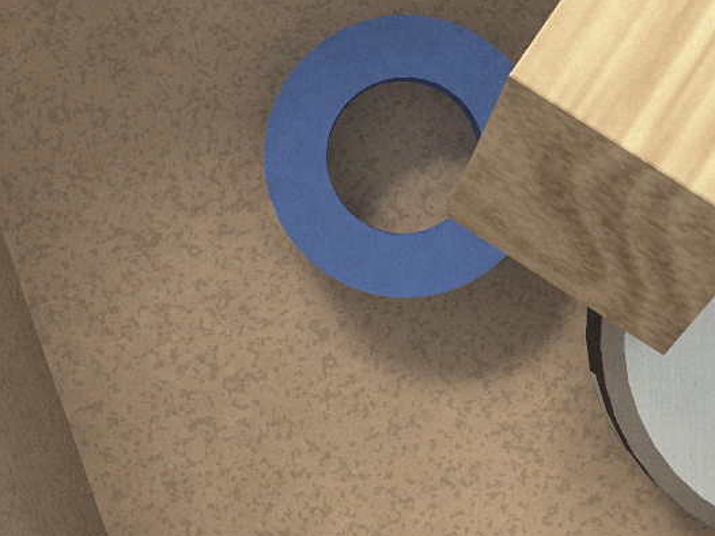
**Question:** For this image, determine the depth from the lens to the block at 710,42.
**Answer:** 34.8 cm

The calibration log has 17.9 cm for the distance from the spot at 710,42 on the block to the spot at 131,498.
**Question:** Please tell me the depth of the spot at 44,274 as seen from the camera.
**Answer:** 47.2 cm

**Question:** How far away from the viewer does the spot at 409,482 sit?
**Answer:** 47.4 cm

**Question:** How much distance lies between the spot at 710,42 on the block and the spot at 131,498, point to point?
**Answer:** 17.9 cm

